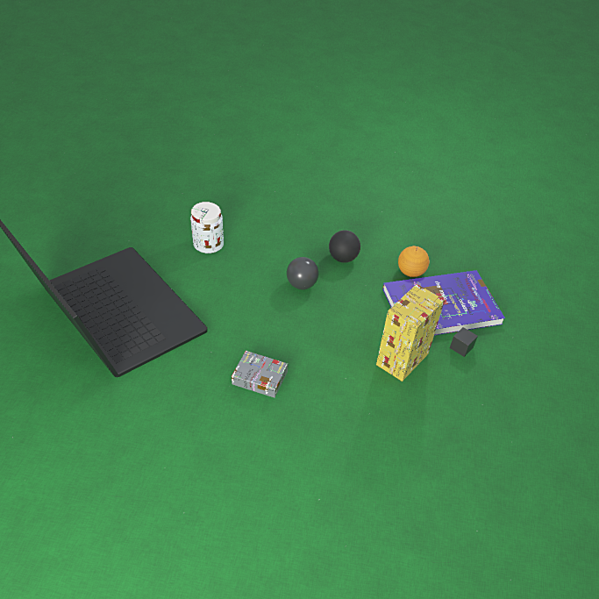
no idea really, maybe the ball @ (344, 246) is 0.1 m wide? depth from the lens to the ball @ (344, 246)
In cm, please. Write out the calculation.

Real size ≈ 6.9 cm
Edges: (333, 235), (355, 257)
Size in pixels = √((355 - 333)² + (257 - 235)²) = 31 px
Focal length ≈ 650 px
Distance = focal length · real size / size in pixels = 650 · 6.9 / 31 = 144.7 cm
